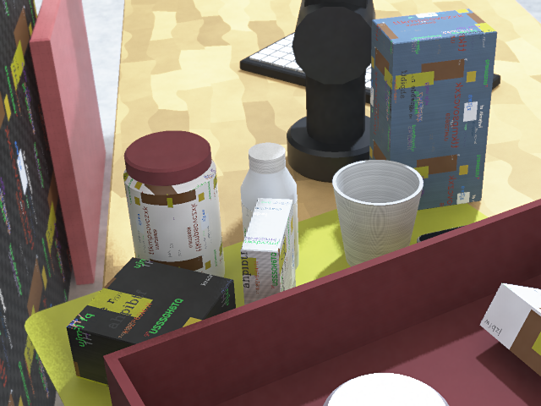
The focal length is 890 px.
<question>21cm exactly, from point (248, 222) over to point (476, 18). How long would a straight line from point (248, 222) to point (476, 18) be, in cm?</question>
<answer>21cm</answer>
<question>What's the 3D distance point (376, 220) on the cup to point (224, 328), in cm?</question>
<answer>Around 13.8cm</answer>
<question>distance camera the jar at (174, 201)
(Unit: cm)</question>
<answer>Around 51.7cm</answer>
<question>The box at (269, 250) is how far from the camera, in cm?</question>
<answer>Around 48.9cm</answer>
